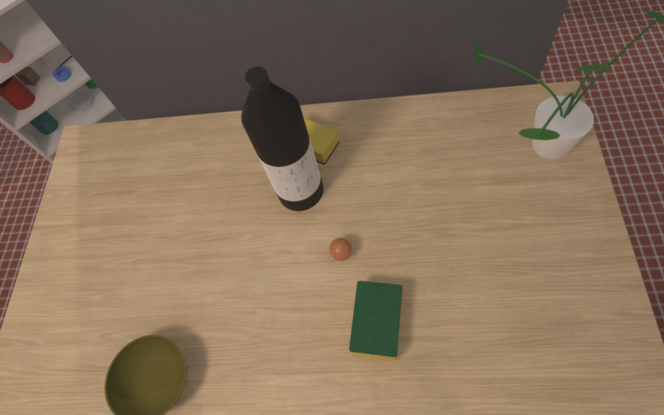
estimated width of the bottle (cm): 8
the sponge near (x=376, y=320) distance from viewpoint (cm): 72
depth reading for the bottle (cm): 67
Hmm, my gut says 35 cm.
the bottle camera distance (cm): 67
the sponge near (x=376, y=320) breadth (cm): 7
